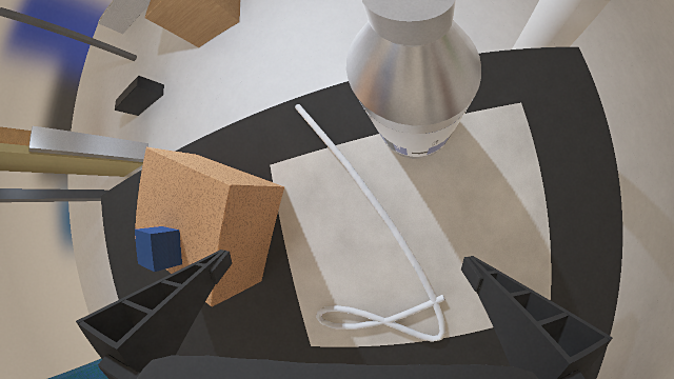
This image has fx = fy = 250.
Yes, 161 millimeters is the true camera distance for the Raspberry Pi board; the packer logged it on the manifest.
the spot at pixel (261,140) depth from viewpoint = 255 millimeters
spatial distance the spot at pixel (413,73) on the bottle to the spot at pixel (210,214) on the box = 169 millimeters
